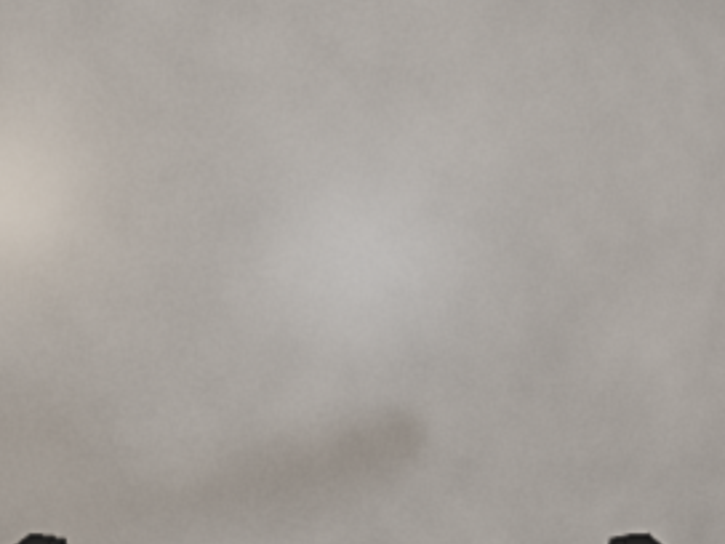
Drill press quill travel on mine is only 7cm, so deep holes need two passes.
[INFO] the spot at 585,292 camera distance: 20cm.
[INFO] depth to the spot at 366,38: 18cm.
